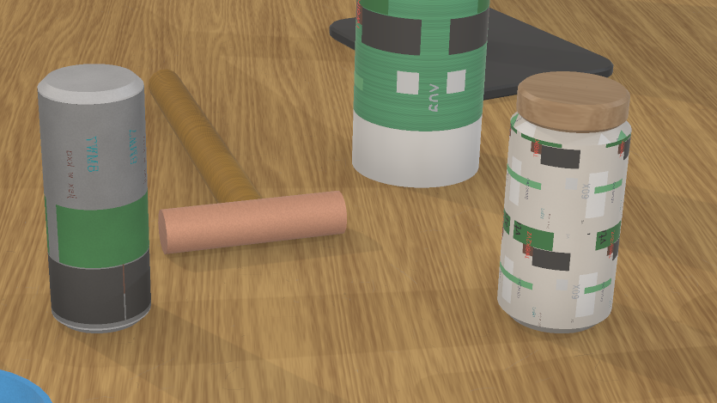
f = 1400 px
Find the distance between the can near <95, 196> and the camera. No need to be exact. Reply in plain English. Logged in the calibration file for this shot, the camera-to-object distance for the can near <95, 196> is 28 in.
The camera is 28 in from the can near <95, 196>.

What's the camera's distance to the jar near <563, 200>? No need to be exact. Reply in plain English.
The camera is 29 in from the jar near <563, 200>.

